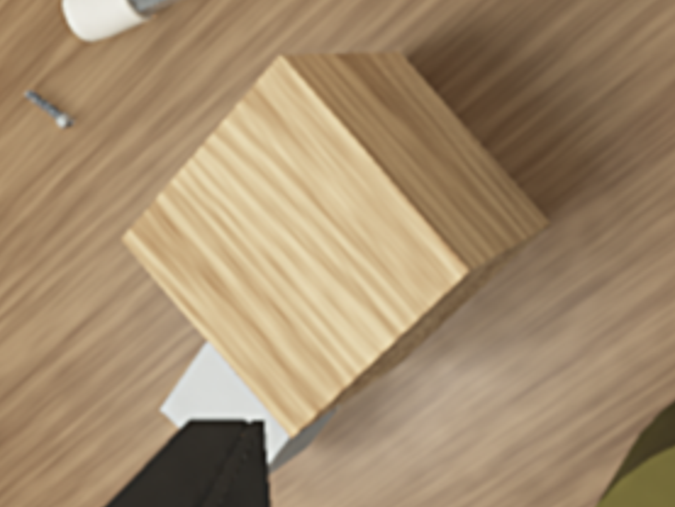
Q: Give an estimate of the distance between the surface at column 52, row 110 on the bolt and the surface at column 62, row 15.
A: 2.8 centimetres.
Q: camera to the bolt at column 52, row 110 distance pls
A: 34 centimetres.
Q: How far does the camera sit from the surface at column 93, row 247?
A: 34.7 centimetres.
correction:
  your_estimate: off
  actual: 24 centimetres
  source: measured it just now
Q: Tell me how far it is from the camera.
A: 24 centimetres.
